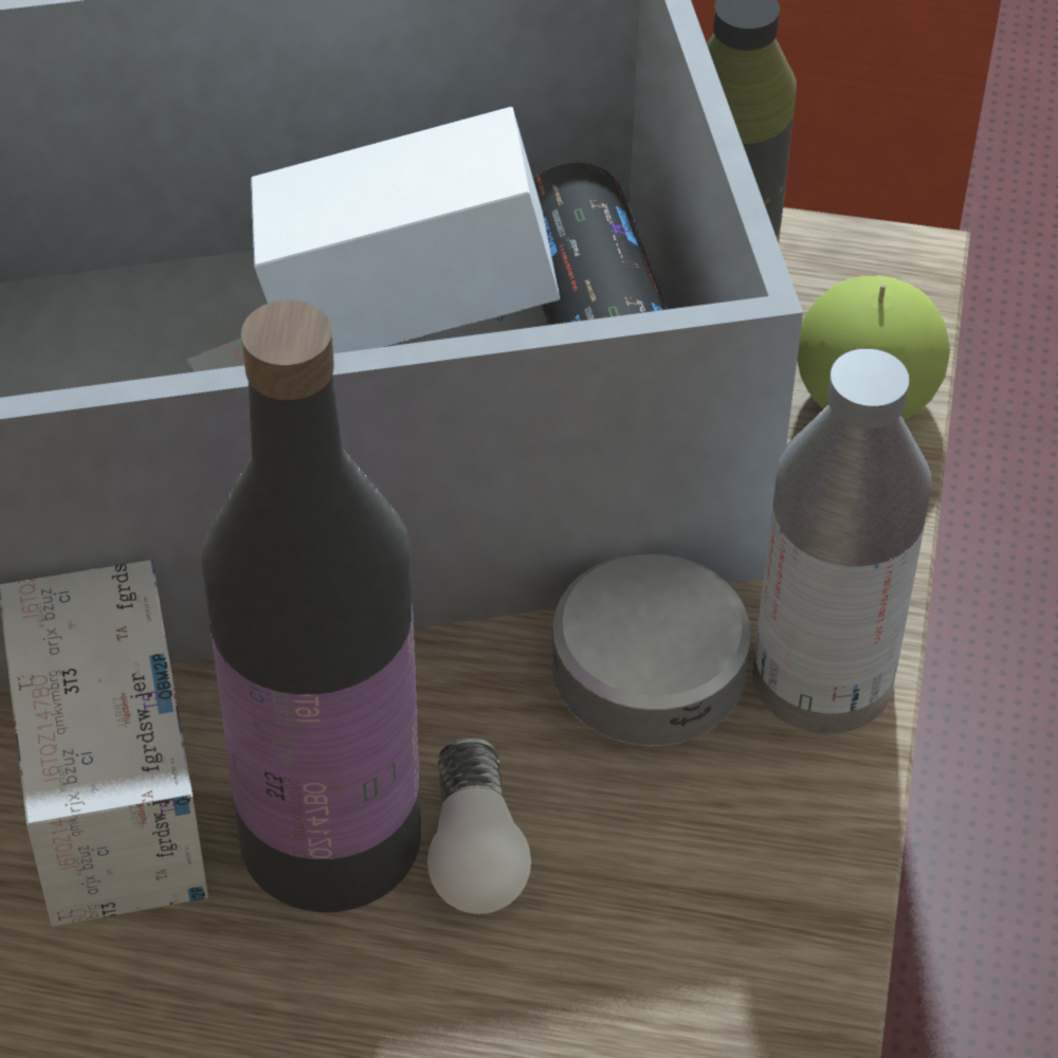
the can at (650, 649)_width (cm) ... 8
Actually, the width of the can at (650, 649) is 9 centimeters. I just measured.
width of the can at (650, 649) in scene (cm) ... 9
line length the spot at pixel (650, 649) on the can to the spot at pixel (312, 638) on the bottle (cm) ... 24
